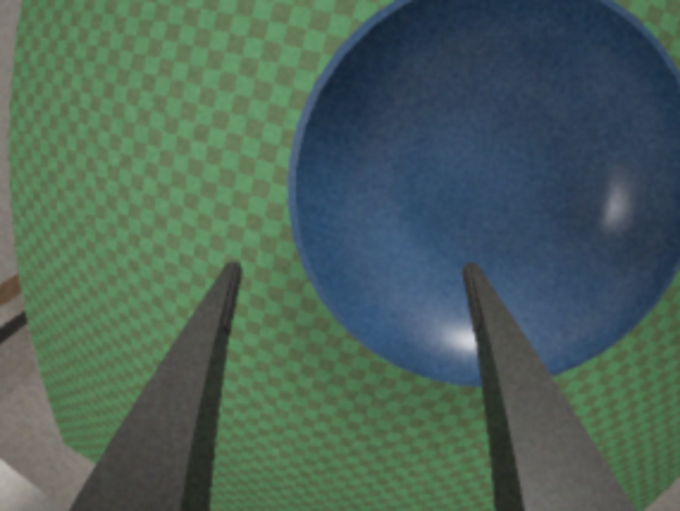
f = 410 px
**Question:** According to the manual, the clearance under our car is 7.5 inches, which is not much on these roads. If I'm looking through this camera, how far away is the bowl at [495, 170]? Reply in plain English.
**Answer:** Close to 6.4 inches.

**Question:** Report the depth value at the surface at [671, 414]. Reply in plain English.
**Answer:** That's 8.1 inches.

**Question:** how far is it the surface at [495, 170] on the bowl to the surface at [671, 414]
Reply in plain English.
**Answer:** Approximately 9 inches.

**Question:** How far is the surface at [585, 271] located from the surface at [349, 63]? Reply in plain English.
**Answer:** Close to 5.4 inches.

